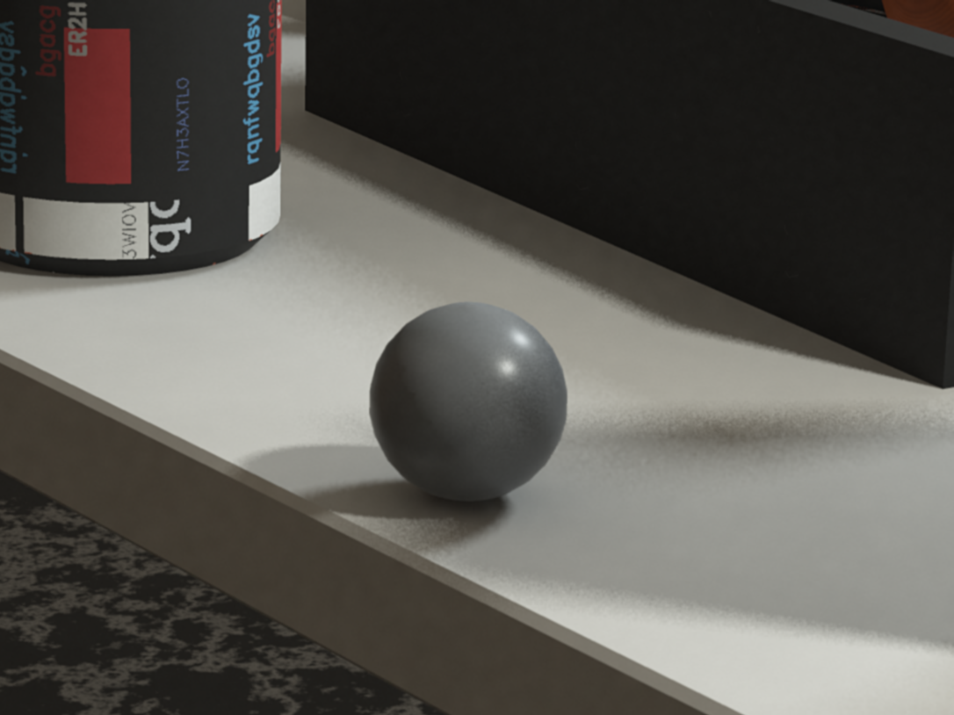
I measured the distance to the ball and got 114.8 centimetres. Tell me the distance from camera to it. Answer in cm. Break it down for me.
Depth ≈ 114.8 cm (your figure)
So the depth is 114.8 cm.
